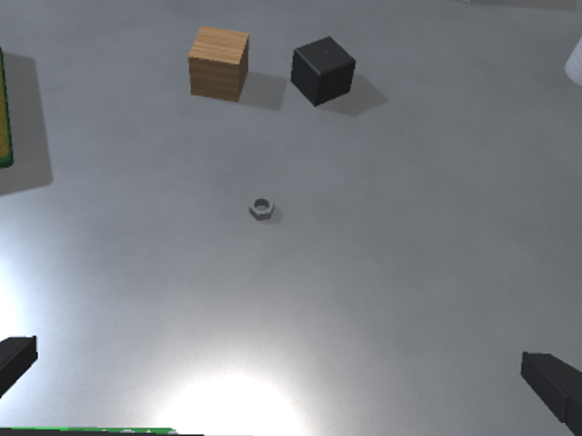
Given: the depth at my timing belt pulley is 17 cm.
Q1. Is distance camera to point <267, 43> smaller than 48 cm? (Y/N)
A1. Y

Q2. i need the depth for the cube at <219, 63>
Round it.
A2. Depth: 27 cm.

